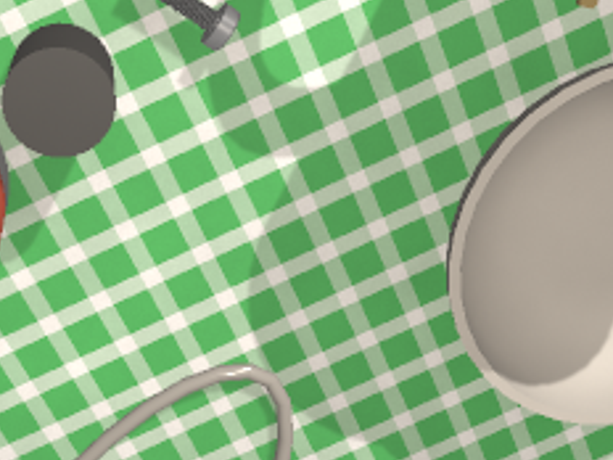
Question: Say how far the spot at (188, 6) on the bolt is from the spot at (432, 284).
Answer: 10.7 cm

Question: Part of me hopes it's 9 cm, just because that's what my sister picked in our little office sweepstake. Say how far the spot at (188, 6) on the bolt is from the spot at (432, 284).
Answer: 10.7 cm

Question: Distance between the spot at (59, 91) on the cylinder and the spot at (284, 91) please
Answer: 6.4 cm

